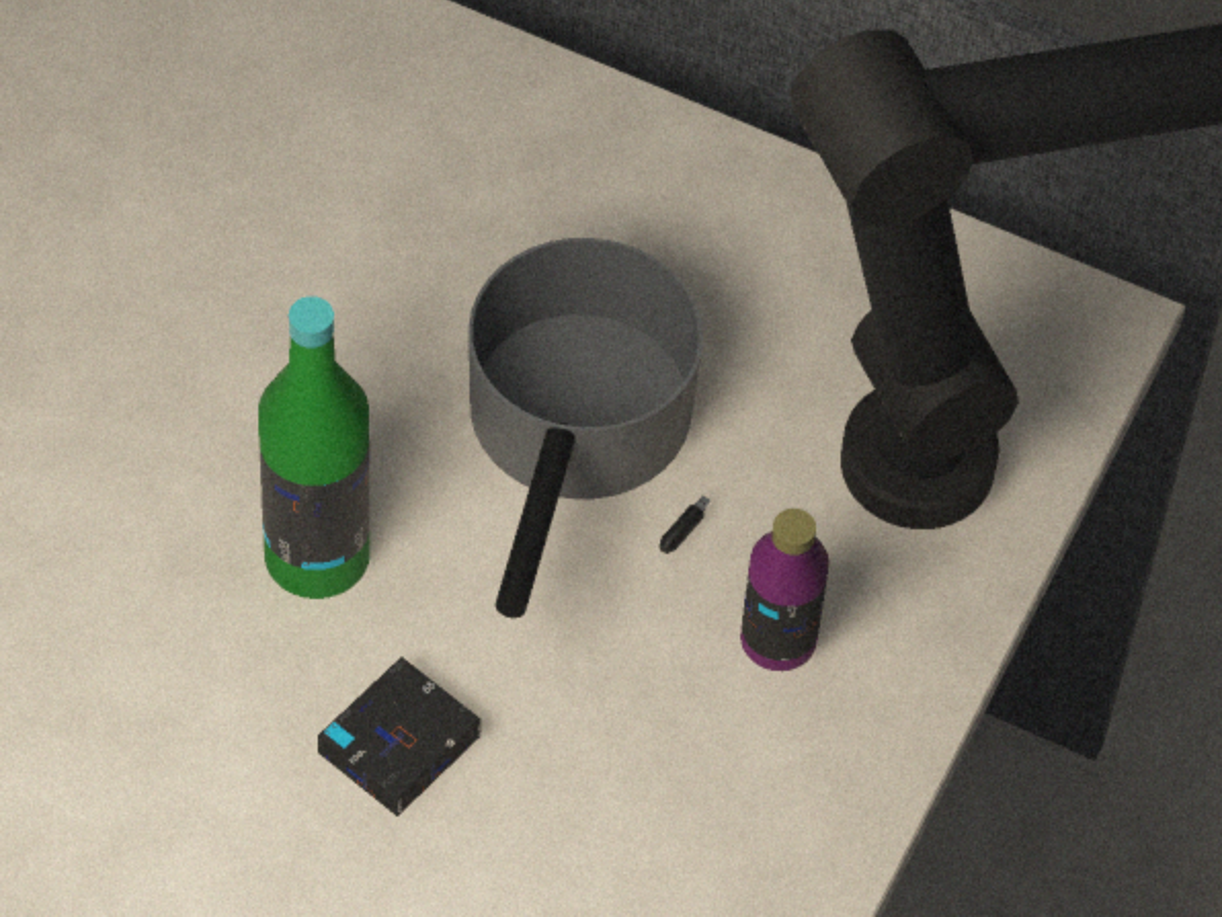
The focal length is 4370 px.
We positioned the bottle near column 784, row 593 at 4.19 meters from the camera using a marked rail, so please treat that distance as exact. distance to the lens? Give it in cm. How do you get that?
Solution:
Depth = 419.0 cm, as given
Answer: 419.0 cm
